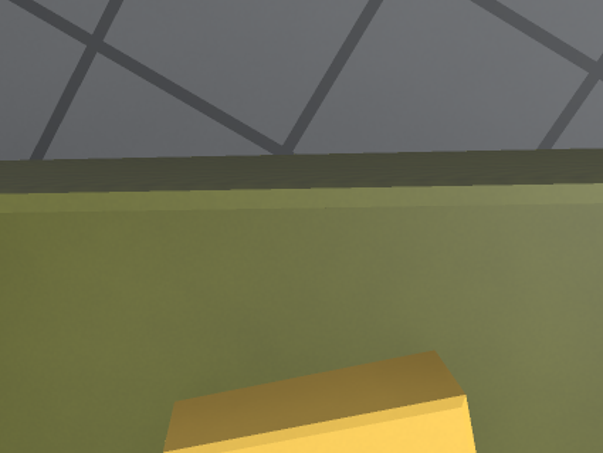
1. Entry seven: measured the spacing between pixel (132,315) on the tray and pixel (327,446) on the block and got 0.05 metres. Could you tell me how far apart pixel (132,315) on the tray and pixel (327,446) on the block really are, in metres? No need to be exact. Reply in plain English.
In the real scene, pixel (132,315) on the tray and pixel (327,446) on the block are separated by 0.05 metres, point to point.
